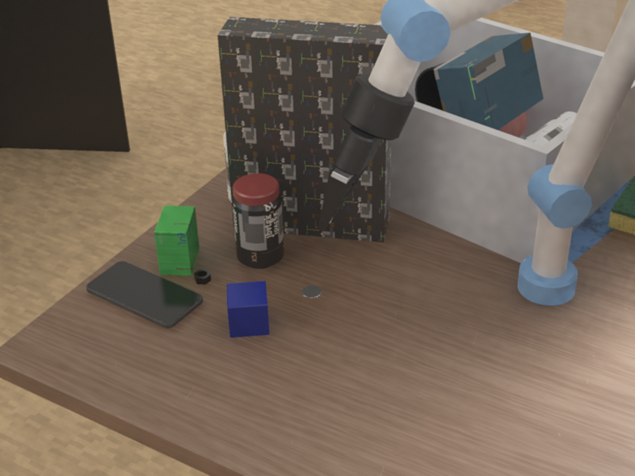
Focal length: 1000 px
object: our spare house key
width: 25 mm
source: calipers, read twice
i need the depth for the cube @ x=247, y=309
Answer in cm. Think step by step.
Actual span: about 4.6 cm
Edges: (228, 310), (267, 307)
Apparent span = sqrt((267 - 228)^2 + (310 - 307)^2) = 39 px
Depth = focal length * actual span / apparent span = 1000 * 4.6 / 39 = 117.9 cm
